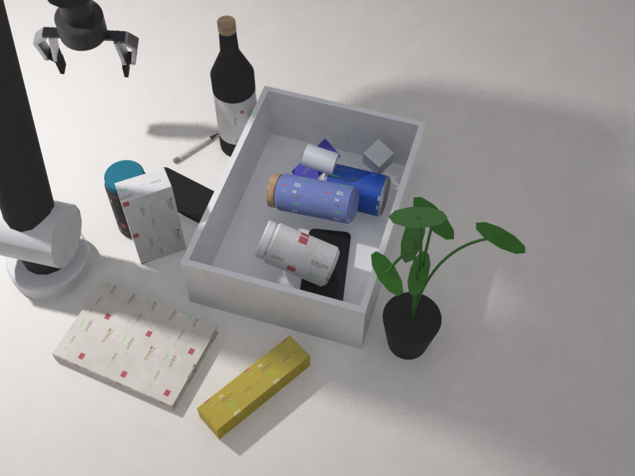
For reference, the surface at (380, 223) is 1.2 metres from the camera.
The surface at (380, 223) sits 1.2 metres from the camera.
